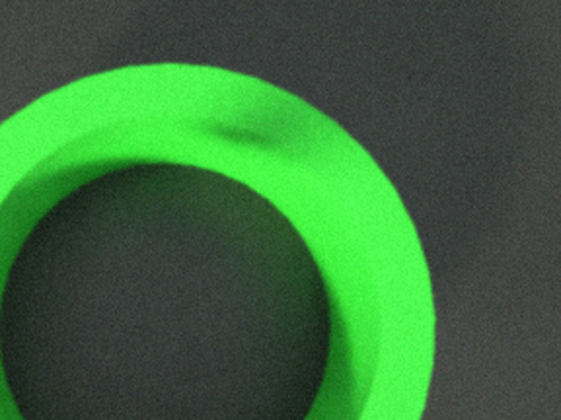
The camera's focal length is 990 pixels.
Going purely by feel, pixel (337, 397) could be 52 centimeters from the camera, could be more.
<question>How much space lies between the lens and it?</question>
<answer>20.6 centimeters</answer>
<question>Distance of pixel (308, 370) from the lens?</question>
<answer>22.8 centimeters</answer>
